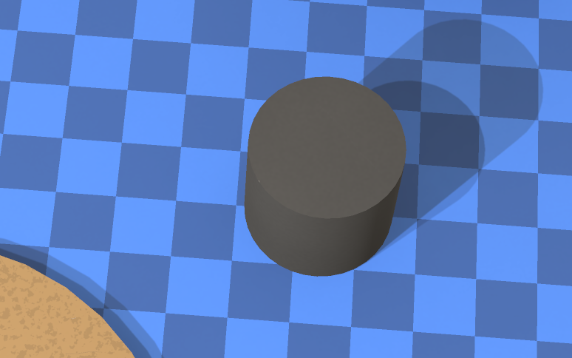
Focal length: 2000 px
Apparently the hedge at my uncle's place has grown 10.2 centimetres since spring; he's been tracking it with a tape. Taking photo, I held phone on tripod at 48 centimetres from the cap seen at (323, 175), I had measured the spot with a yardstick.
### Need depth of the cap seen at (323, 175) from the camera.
48 centimetres

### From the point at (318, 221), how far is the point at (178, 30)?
8.6 centimetres

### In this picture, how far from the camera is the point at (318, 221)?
47.7 centimetres

